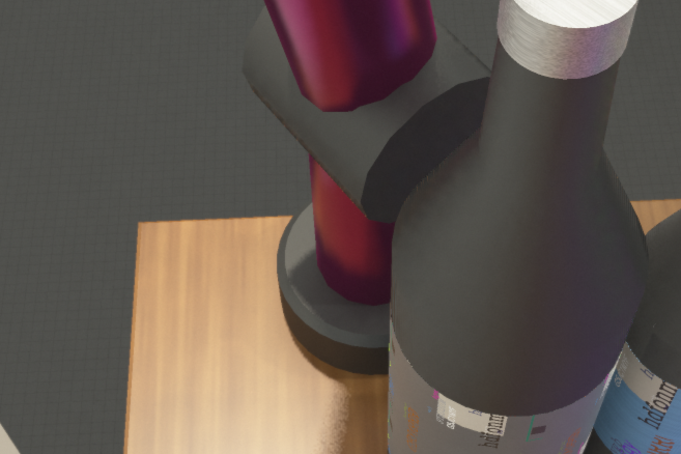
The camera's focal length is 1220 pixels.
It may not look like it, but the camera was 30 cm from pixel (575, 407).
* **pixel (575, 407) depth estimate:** 30 cm
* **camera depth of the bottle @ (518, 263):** 25.5 cm
